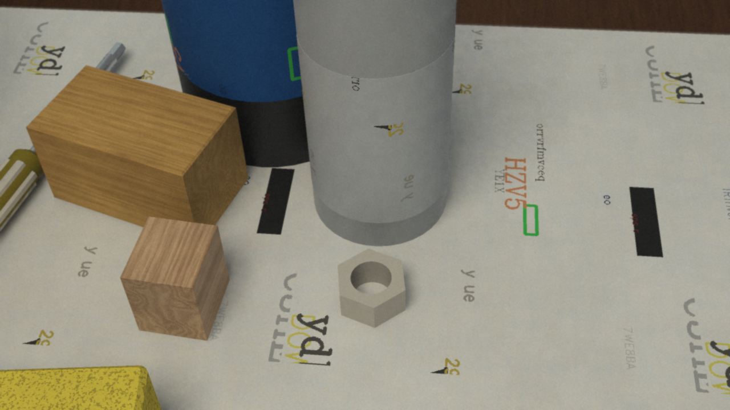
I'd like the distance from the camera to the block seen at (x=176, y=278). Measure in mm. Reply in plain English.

The block seen at (x=176, y=278) sits 349 mm from the camera.

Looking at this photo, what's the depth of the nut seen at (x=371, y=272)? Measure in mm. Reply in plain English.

The distance between the lens and the nut seen at (x=371, y=272) is 384 mm.

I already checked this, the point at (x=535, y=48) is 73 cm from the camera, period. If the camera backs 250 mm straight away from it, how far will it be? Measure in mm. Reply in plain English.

Going by the figure you gave, it's 980 mm.

